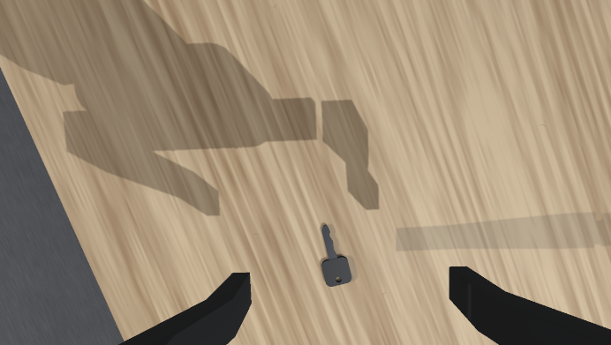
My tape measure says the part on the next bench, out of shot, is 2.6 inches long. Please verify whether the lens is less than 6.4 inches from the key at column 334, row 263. No.
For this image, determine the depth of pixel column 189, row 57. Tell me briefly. Around 8.6 inches.
